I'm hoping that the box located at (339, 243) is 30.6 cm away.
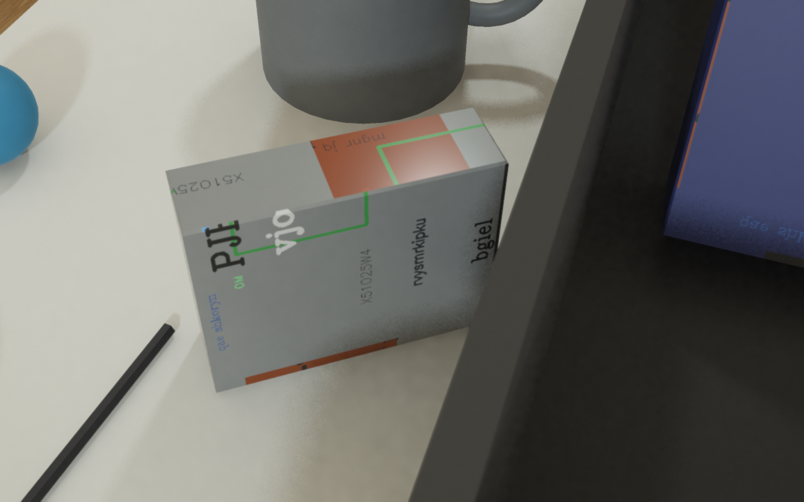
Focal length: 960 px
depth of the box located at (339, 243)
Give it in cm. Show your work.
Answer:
Real size ≈ 9.3 cm
Edge pixels: (189, 282), (501, 213)
Size in pixels = √((501 - 189)² + (282 - 213)²) = 320 px
Distance = focal length × real size / size in pixels = 960 × 9.3 / 320 = 27.9 cm
